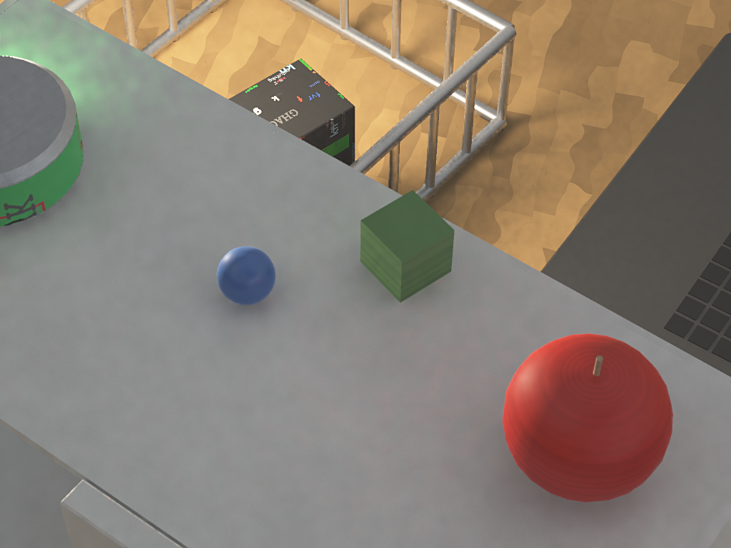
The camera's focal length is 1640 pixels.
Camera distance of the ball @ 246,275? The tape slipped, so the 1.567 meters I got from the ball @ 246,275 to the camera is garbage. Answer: The depth at the ball @ 246,275 is 0.708 meters.
